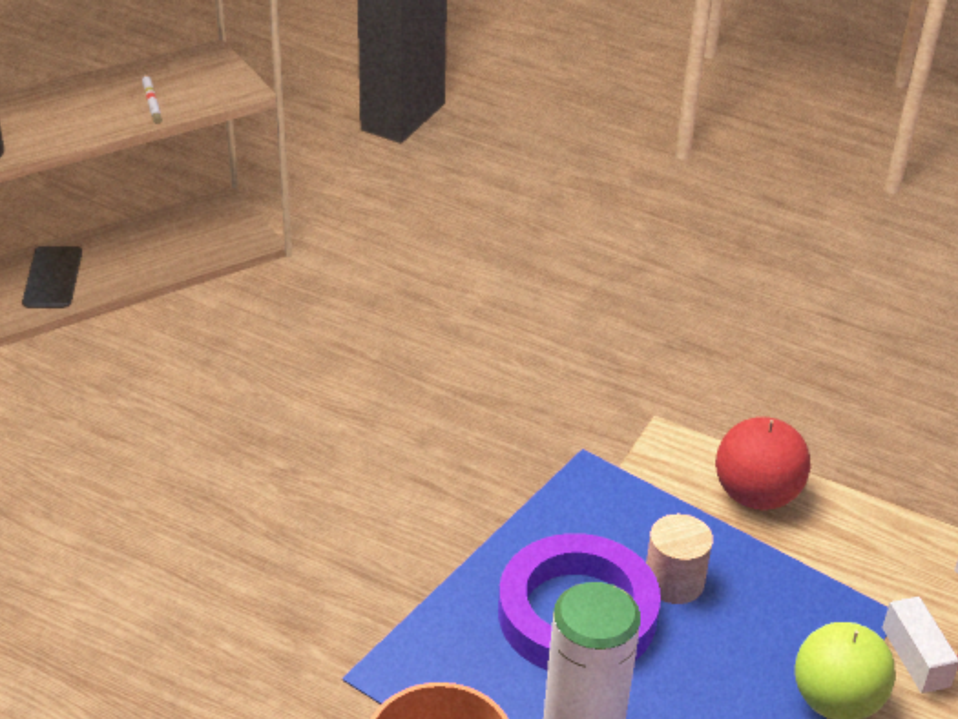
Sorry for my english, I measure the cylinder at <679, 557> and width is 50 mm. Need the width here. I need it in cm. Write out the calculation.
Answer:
Physical span ≈ 5.0 cm (as stated)
There's nothing to calculate: the width is 5.0 cm.
